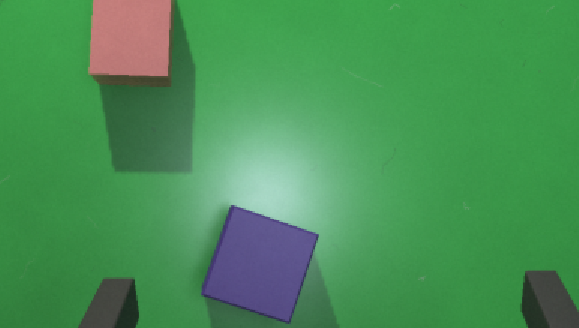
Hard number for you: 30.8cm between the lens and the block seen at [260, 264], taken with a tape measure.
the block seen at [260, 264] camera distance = 30.8cm
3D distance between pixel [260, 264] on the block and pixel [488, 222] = 12.4cm
